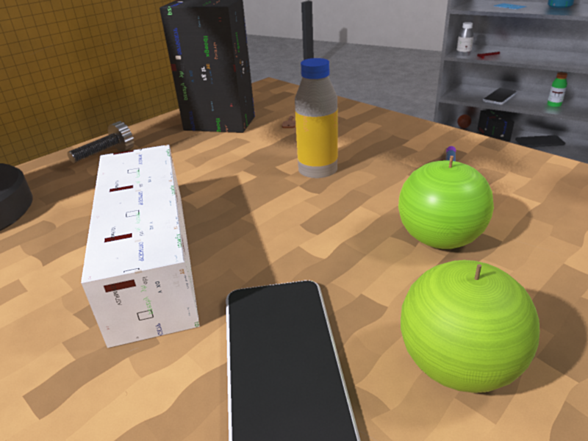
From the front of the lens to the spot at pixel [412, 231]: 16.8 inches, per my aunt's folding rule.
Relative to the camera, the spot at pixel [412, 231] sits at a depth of 16.8 inches.
